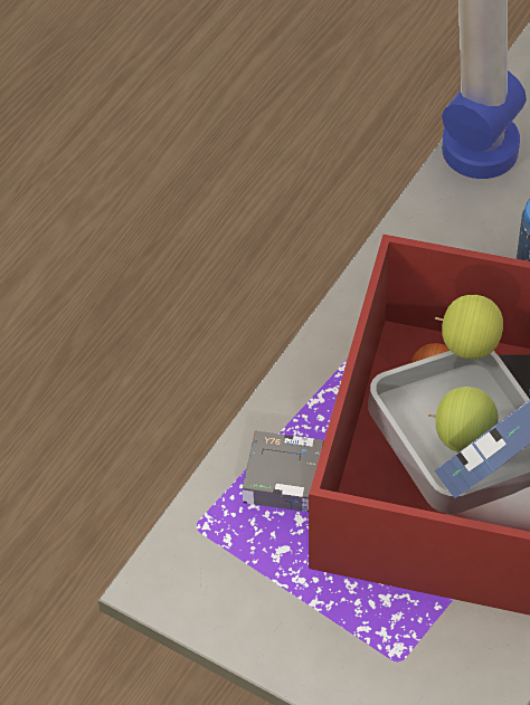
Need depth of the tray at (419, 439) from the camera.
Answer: 2.67 m
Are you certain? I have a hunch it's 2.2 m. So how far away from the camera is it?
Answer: 2.67 m
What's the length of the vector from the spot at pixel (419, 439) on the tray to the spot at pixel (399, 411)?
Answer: 0.05 m
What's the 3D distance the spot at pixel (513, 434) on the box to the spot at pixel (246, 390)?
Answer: 1.12 m
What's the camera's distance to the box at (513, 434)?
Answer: 2.51 m
